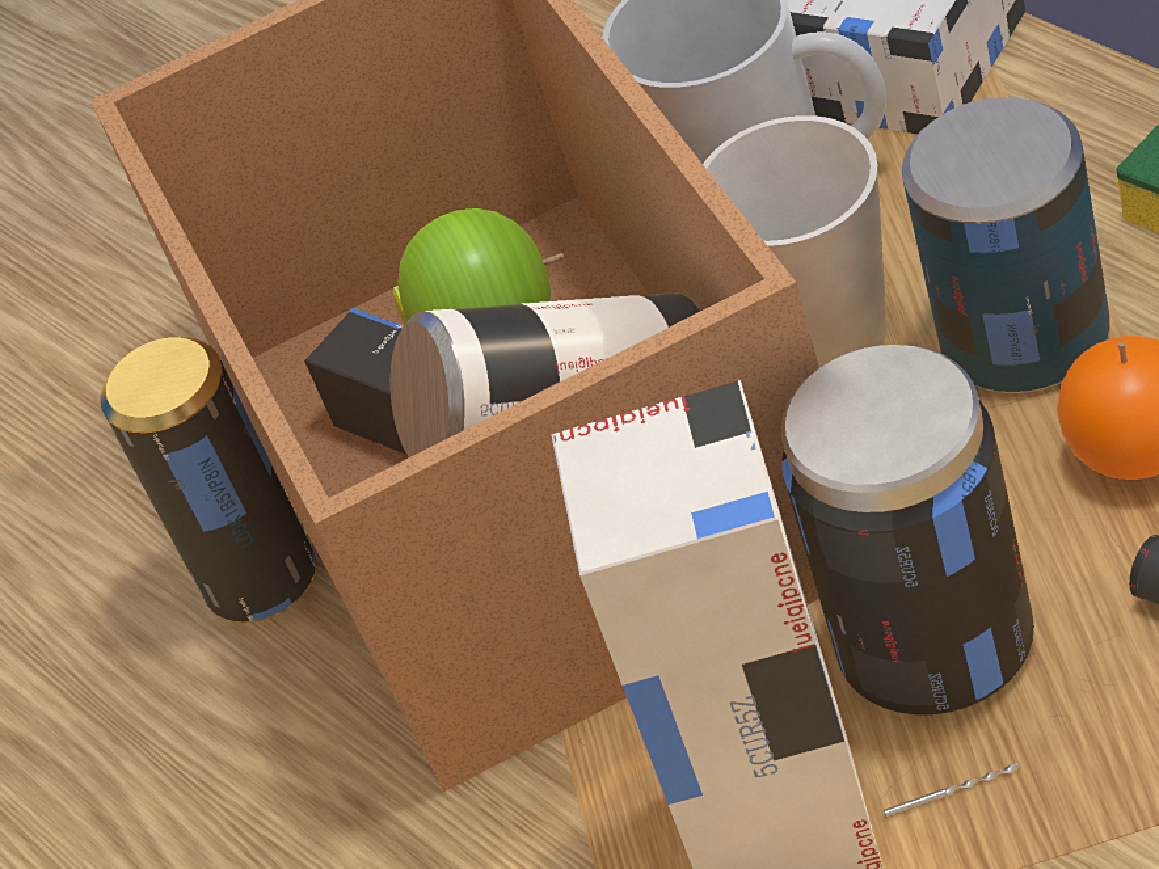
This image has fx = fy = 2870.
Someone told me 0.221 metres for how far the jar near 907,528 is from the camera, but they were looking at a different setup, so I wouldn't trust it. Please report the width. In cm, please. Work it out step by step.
Distance from the camera ≈ 107.6 cm
Opposite edges: (808, 558), (1008, 501)
Span in the image = sqrt((1008 - 808)^2 + (558 - 501)^2) = 208 px
Actual span = distance from the camera * span in the image / focal length = 107.6 * 208 / 2870 = 7.8 cm
